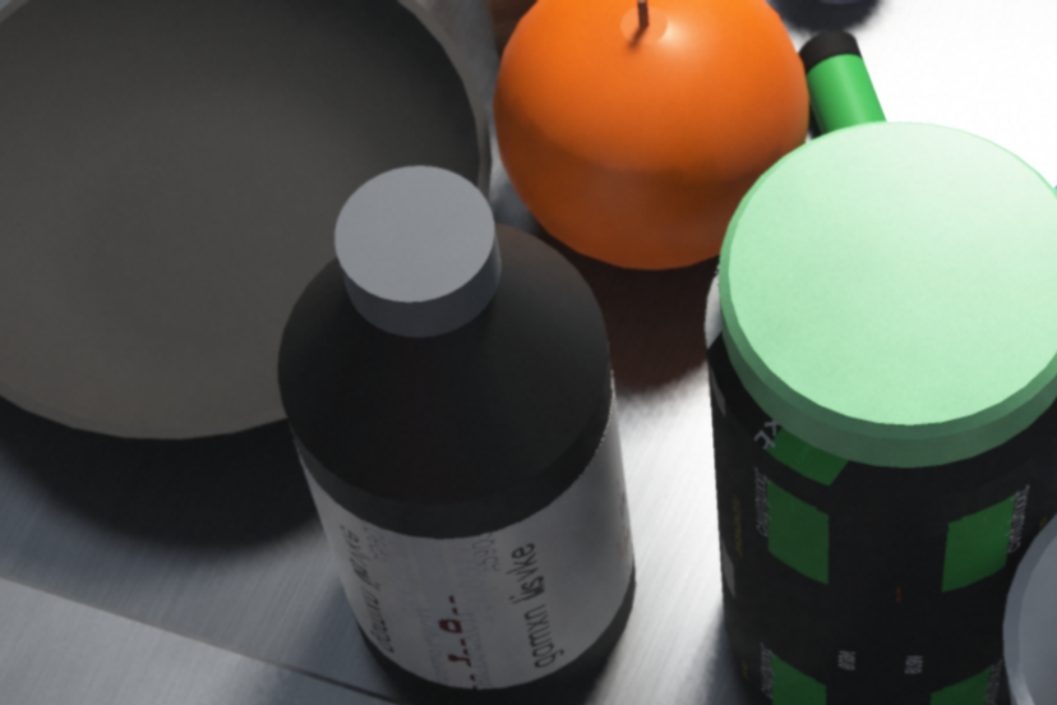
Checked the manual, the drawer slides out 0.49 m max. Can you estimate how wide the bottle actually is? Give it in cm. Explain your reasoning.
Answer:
Distance ≈ 57.7 cm
Edge pixels: (310, 489), (613, 388)
Span in pixels = √((613 - 310)² + (489 - 388)²) = 319 px
Focal length ≈ 2850 px
Real span = distance · span in pixels / focal length = 57.7 · 319 / 2850 = 6.5 cm
